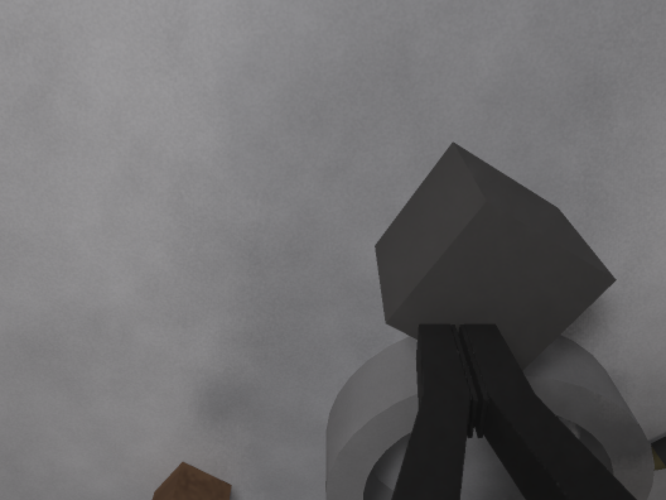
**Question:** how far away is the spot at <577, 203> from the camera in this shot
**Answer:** 15.2 centimetres

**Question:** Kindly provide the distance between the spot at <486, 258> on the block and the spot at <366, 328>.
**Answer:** 6.2 centimetres

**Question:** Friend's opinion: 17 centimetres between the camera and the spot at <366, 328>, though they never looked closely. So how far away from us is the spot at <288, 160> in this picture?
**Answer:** 14.6 centimetres

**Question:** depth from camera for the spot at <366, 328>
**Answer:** 17.3 centimetres

